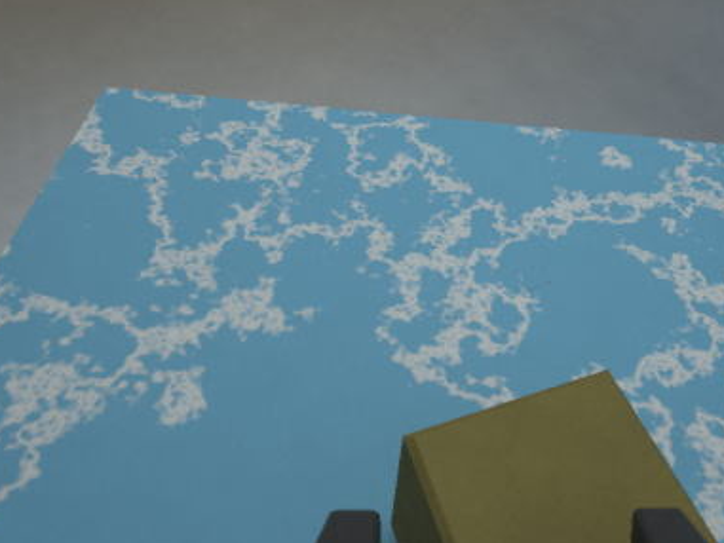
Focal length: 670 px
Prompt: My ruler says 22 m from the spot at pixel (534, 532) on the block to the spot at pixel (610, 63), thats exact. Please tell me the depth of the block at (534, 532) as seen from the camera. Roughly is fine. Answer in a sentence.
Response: The camera is 10 cm from the block at (534, 532).

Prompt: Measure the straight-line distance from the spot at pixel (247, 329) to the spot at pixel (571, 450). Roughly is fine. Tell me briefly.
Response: 9 cm or so.

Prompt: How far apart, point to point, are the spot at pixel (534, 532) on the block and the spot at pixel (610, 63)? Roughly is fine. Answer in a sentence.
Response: About 22 cm, going by the photo. Is 22 m a typo?

